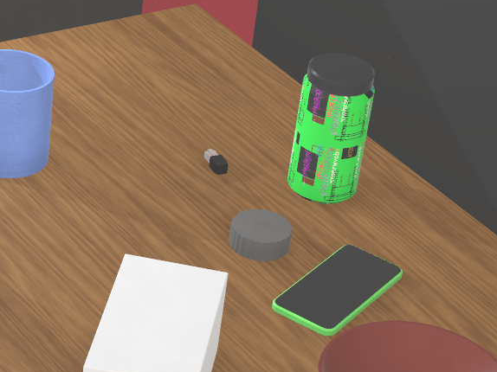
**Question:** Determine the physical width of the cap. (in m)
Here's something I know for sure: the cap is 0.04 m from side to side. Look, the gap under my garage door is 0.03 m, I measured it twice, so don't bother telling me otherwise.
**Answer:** You said it's 0.04 m.

